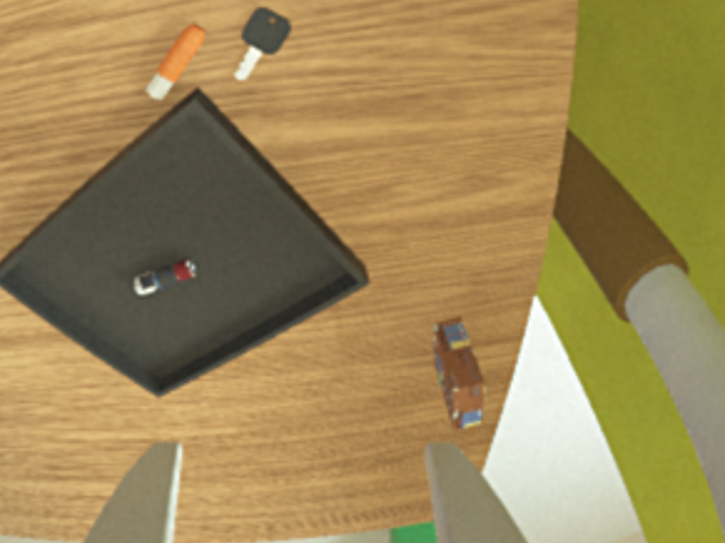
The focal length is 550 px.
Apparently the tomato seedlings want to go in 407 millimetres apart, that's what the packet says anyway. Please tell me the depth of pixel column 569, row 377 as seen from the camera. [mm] 2070
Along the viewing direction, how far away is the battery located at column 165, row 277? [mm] 395
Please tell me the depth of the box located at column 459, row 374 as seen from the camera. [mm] 453
